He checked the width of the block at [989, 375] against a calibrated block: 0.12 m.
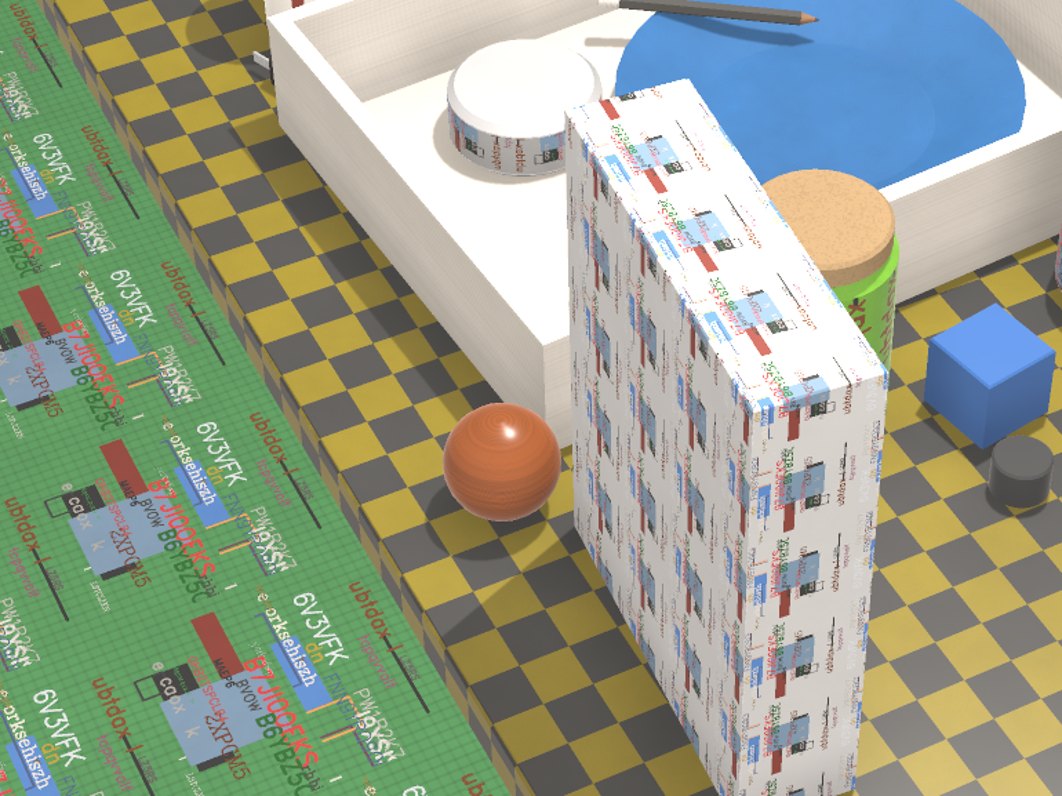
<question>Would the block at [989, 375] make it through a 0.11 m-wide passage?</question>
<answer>Nope</answer>
